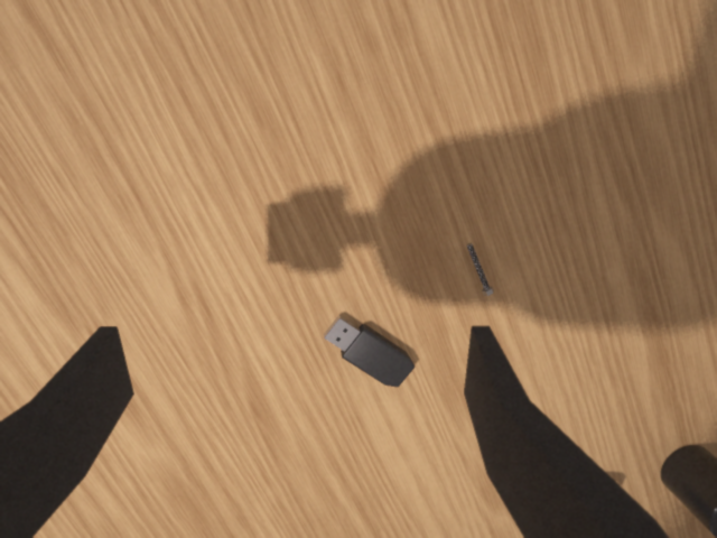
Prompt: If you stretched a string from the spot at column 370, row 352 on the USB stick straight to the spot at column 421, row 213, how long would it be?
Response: 3 inches

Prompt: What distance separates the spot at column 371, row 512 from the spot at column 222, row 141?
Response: 8 inches

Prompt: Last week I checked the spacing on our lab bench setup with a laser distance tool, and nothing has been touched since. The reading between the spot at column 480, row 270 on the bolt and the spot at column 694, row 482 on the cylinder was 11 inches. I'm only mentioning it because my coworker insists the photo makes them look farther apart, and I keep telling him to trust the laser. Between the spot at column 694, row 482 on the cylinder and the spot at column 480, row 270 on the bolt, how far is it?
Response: 11 inches

